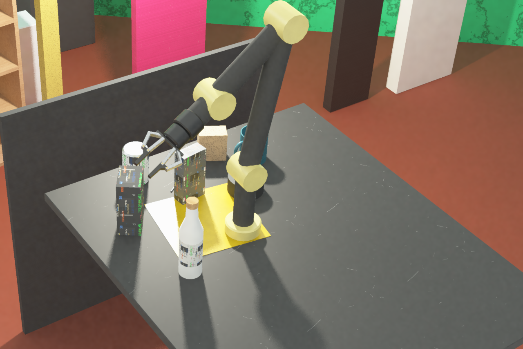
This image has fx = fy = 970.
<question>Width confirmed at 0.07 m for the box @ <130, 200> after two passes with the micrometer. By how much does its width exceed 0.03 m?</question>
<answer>0.04 m</answer>
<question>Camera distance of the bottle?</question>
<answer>2.38 m</answer>
